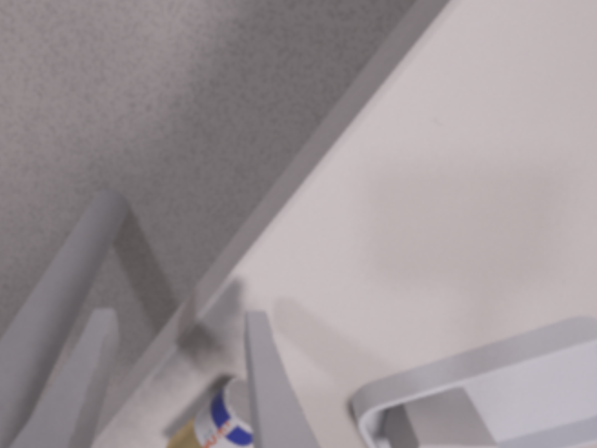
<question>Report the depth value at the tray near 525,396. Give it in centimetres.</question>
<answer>It's about 21.7 cm away.</answer>
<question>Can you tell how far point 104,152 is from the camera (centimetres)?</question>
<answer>Roughly 101.7 cm.</answer>
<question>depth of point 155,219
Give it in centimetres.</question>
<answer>About 111.8 cm from the camera.</answer>
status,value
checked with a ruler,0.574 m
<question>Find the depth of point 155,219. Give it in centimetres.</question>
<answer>The depth is 57.4 cm.</answer>
